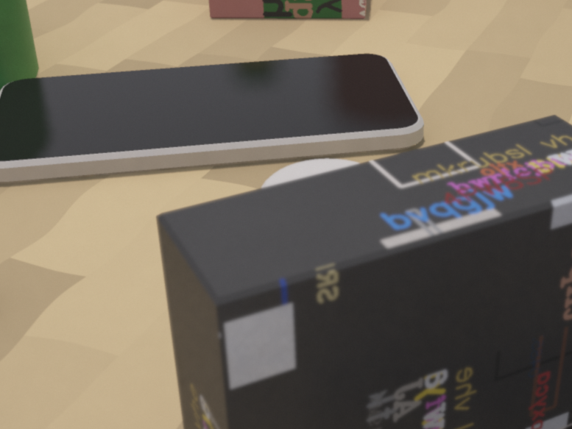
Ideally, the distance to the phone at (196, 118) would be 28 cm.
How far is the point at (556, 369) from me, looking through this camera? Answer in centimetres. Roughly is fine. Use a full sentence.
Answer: The distance between the lens and the point at (556, 369) is 18 cm.
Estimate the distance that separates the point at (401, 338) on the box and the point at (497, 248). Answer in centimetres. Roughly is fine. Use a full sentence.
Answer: A straight line from the point at (401, 338) on the box to the point at (497, 248) would be 2 cm long.
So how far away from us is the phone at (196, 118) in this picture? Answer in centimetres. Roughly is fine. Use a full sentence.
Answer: Seen from the camera, the phone at (196, 118) lies at a depth of 34 cm.
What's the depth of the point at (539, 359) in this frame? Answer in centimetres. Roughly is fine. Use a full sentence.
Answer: The distance between the lens and the point at (539, 359) is 18 cm.
